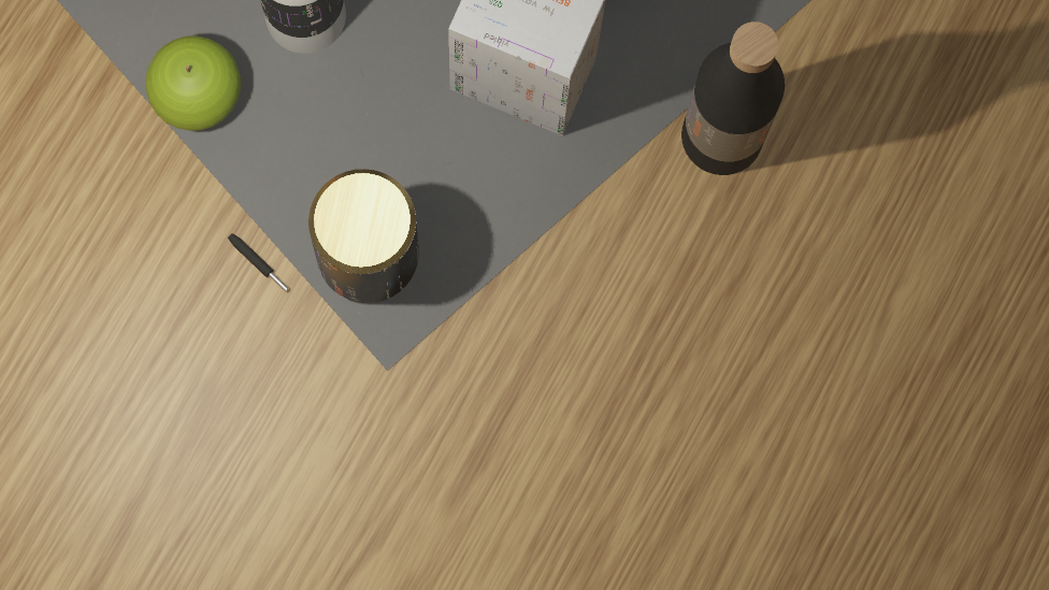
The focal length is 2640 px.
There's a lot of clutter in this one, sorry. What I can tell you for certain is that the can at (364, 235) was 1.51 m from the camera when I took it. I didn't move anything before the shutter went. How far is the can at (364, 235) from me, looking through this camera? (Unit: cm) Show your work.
Depth = 151.0 cm, as given
So the depth is 151.0 cm.
